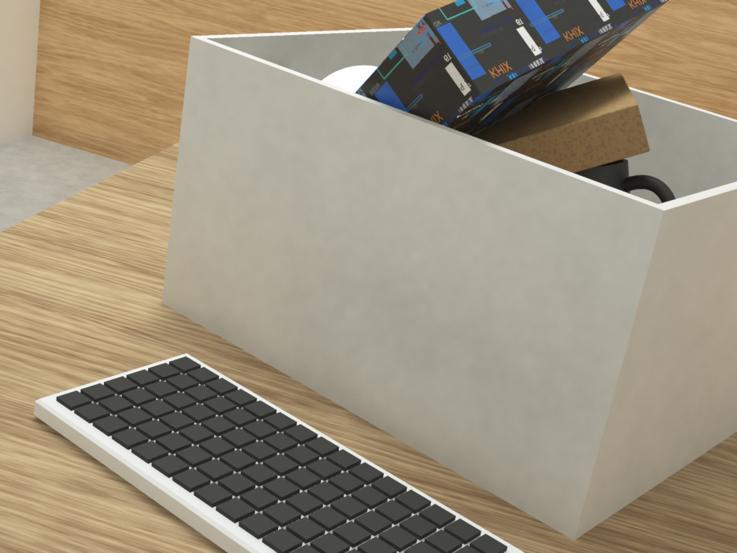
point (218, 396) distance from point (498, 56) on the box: 29.1 centimetres
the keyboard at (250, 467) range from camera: 71.6 centimetres
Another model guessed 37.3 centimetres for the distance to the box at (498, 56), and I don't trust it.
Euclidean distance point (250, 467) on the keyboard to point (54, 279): 33.3 centimetres
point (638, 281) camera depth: 67 centimetres
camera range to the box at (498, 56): 74.1 centimetres
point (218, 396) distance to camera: 79.3 centimetres
